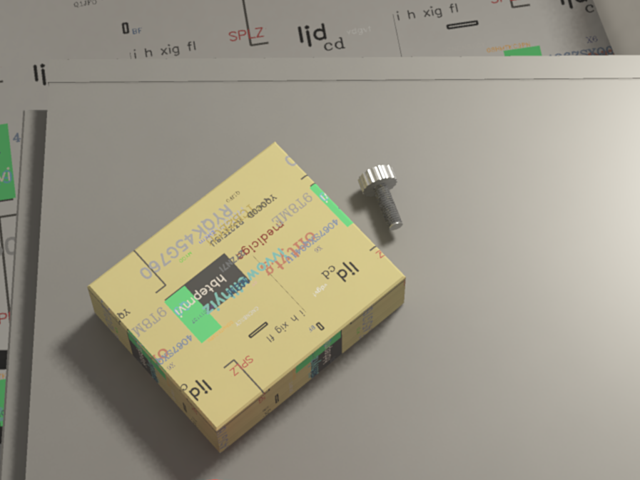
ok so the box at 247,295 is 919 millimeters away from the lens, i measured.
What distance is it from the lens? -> 919 millimeters
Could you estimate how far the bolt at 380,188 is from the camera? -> approximately 963 millimeters
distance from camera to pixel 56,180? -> approximately 979 millimeters
